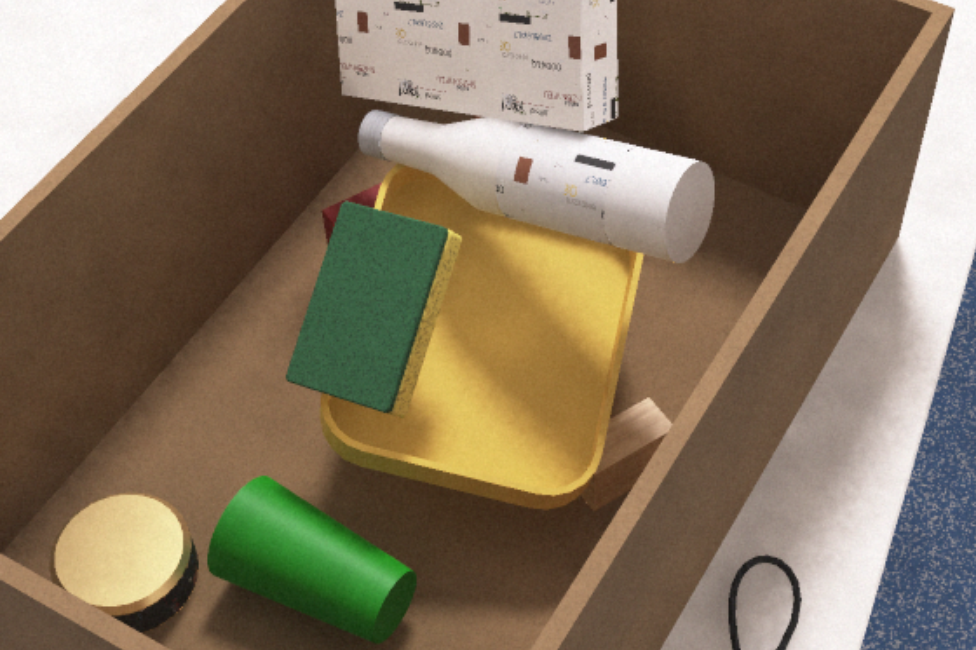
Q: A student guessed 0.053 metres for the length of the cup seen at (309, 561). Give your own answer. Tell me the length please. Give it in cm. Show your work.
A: Depth ~ 98.3 cm
Opposite edges: (221, 516), (407, 609)
Span in the image = sqrt((407 - 221)**2 + (609 - 516)**2) = 208 px
Focal length ~ 1660 px
Actual span = depth * span in the image / focal length = 98.3 * 208 / 1660 = 12.3 cm
